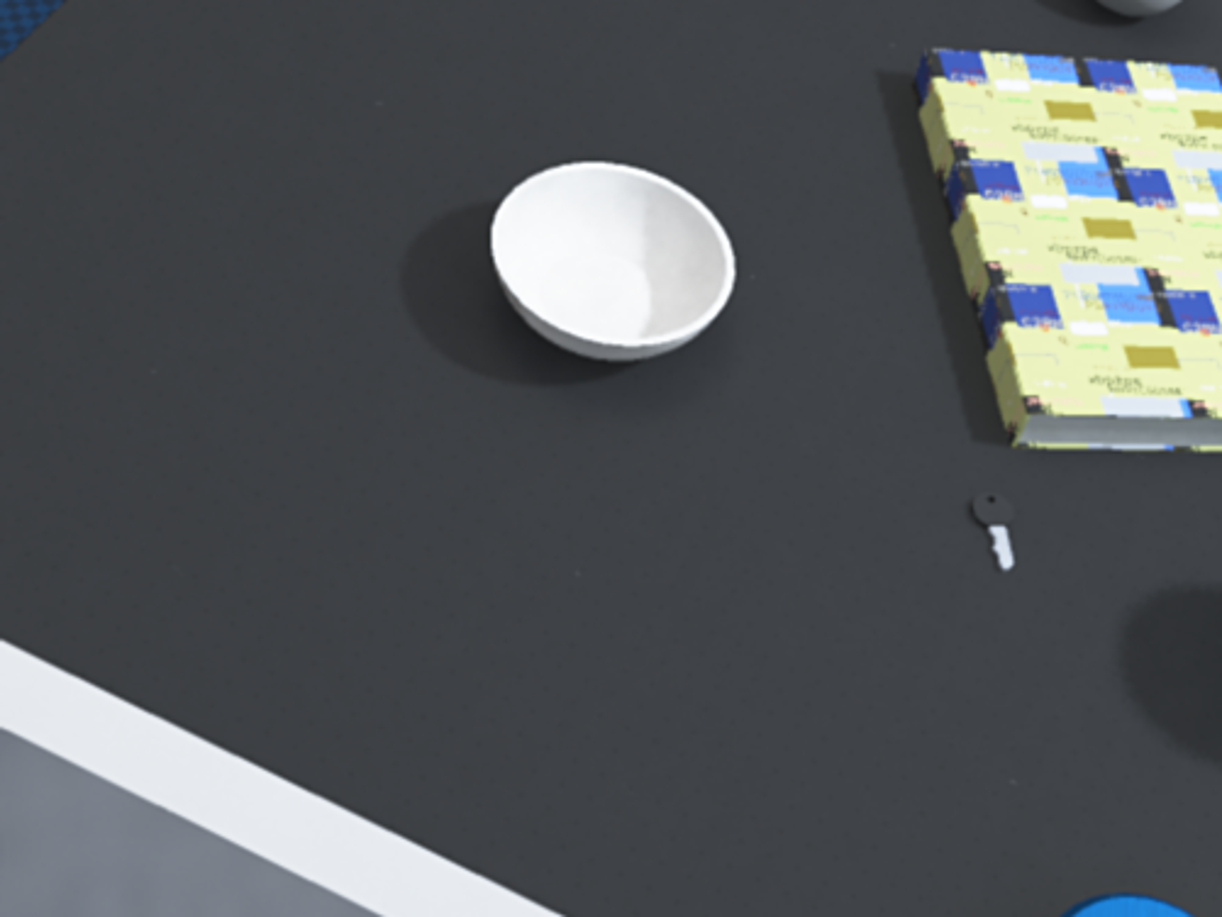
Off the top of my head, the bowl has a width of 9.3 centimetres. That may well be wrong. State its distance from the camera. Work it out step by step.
True span ≈ 10.4 cm
Opposite edges: (496, 262), (732, 262)
Span in pixels = 732 - 496 = 236 px
Focal length ≈ 2370 px
Distance = focal length · true span / span in pixels = 2370 · 10.4 / 236 = 104.4 cm
